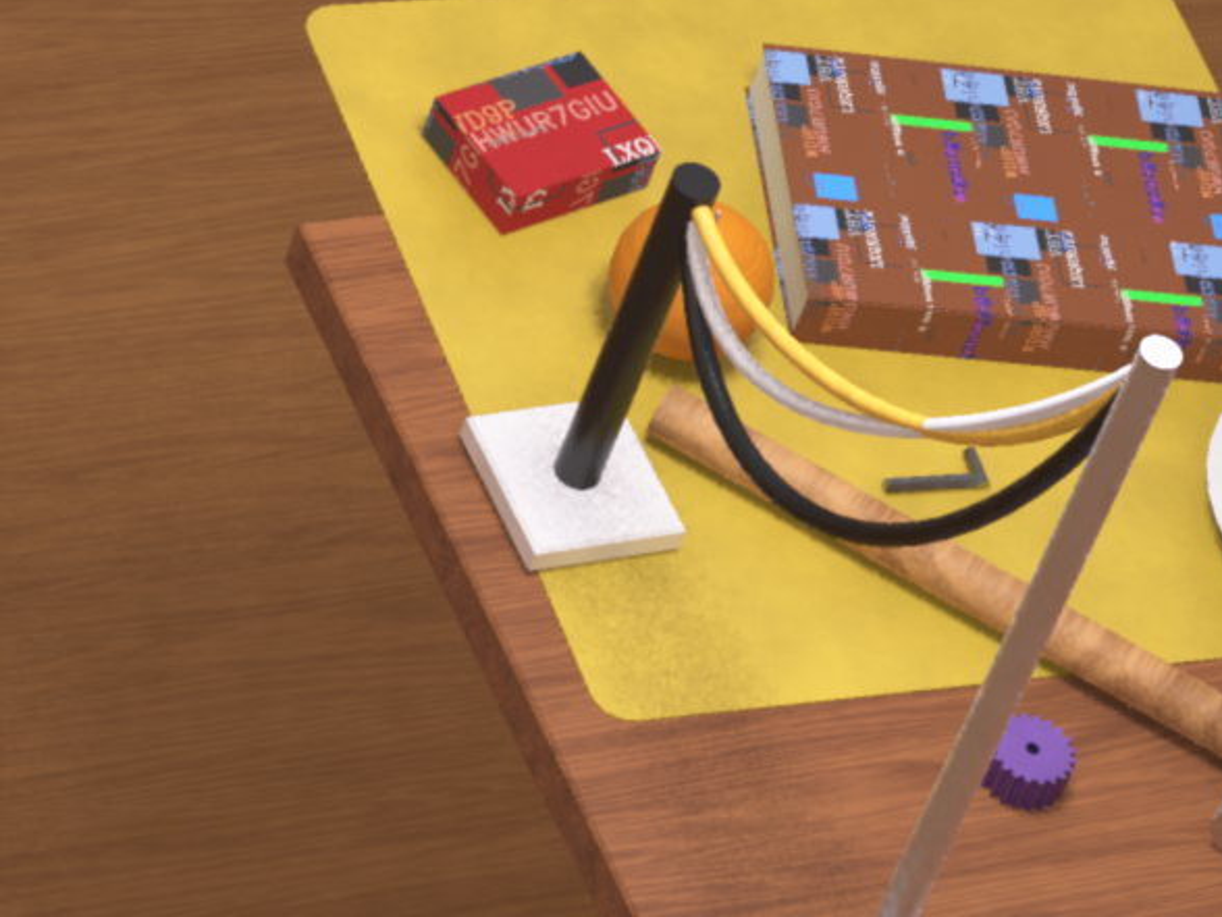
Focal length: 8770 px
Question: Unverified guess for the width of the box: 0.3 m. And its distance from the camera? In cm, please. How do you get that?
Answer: True span ~ 9.0 cm
Edge pixels: (451, 171), (631, 112)
Span in the image = sqrt((631 - 451)**2 + (171 - 112)**2) = 189 px
Distance = focal length * true span / span in the image = 8770 * 9.0 / 189 = 417.6 cm
